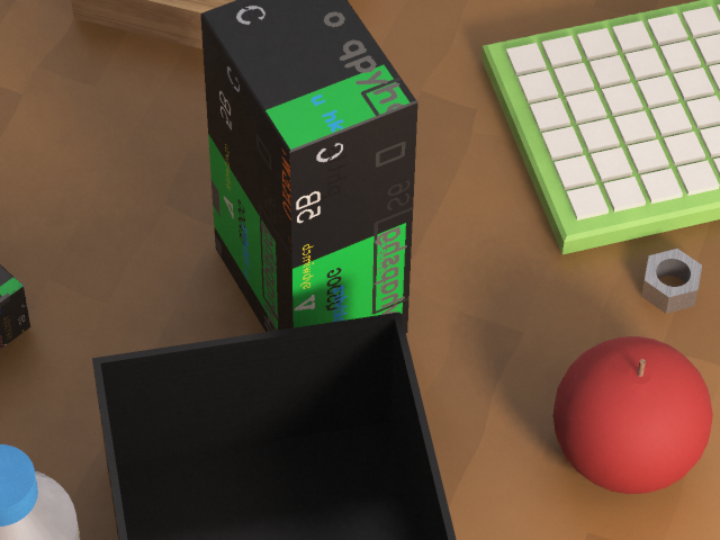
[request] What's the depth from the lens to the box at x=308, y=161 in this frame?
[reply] About 100.3 centimeters
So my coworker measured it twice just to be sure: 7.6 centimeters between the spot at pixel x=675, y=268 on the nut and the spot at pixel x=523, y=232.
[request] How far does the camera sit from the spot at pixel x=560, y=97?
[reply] About 121.1 centimeters
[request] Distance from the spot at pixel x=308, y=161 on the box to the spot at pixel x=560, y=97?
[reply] About 24.6 centimeters
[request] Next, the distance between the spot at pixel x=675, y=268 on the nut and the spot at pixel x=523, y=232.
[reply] 7.6 centimeters
